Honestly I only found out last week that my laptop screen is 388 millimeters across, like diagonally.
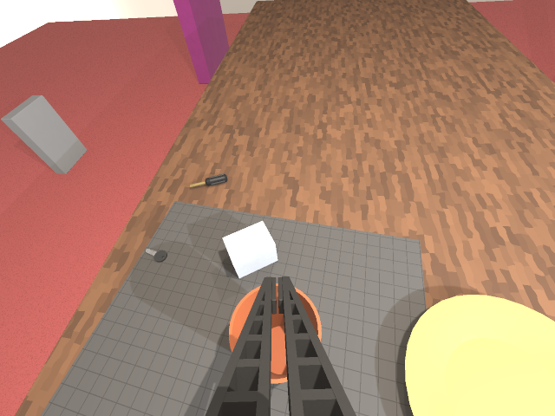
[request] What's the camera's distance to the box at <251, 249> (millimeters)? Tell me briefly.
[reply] That's 352 millimeters.
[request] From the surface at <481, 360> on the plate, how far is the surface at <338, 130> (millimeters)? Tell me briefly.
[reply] Just about 463 millimeters.
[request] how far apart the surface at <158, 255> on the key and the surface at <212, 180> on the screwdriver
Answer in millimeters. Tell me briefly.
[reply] My estimate is 165 millimeters.
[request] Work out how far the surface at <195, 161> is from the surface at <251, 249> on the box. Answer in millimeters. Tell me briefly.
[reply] Close to 290 millimeters.
